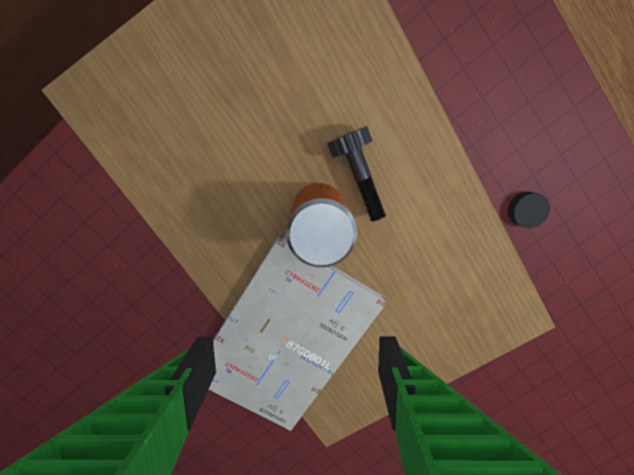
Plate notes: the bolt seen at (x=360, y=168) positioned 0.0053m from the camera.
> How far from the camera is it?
About 0.406m, going by the photo. Is 0.0053m a typo?
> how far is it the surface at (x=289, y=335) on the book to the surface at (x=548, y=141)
0.395m
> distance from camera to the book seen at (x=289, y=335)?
0.478m
